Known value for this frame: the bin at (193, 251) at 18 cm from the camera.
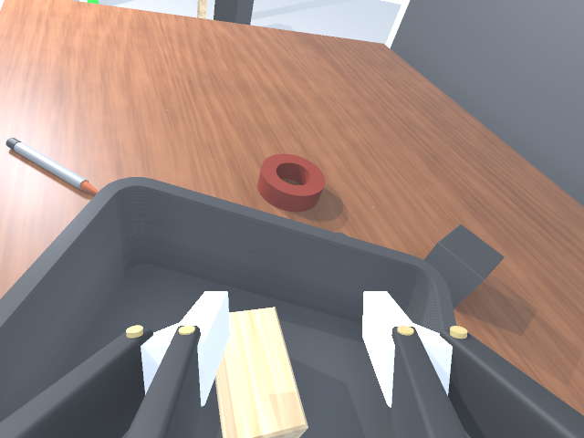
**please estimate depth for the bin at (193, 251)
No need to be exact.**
18 cm

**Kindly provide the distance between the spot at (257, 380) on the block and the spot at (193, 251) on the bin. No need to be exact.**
Around 8 cm

